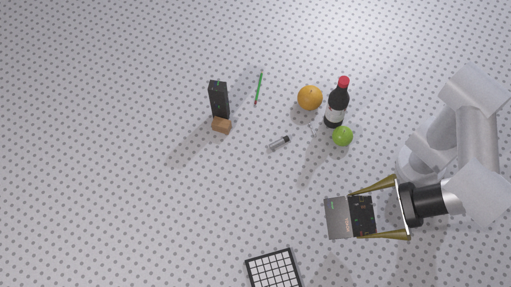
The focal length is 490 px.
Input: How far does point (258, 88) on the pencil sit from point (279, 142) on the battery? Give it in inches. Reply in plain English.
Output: Roughly 8.2 in.
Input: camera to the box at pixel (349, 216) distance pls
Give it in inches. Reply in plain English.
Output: Approximately 44.7 in.
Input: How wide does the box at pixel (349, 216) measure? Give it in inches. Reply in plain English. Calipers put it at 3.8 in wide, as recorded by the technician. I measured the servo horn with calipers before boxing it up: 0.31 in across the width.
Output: Based on your figure, 3.8 in.
